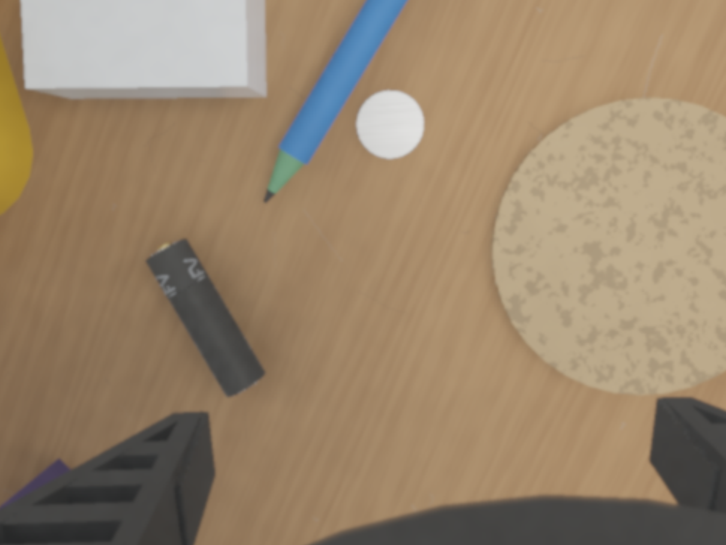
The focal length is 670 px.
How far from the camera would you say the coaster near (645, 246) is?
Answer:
20.4 centimeters
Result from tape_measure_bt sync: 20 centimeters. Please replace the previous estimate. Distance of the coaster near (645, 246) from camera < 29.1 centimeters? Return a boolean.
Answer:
true
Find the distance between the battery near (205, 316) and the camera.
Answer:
20.2 centimeters
